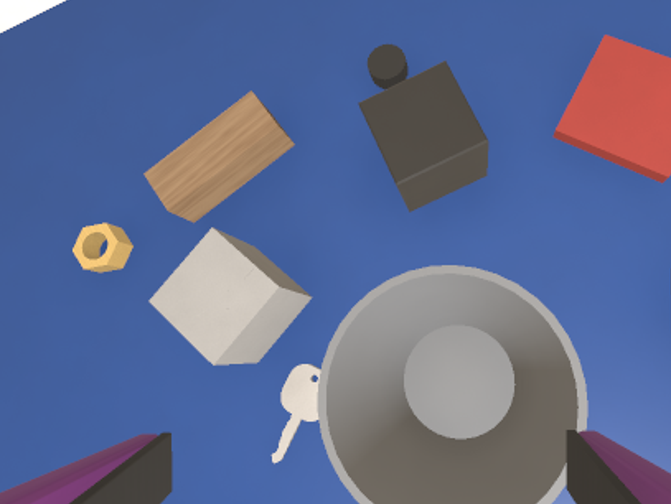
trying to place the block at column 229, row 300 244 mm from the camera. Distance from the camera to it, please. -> 243 mm
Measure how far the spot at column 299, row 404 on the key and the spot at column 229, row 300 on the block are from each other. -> 71 mm
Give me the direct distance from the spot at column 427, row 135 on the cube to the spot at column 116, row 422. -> 238 mm
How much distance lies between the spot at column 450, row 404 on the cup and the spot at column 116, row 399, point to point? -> 193 mm
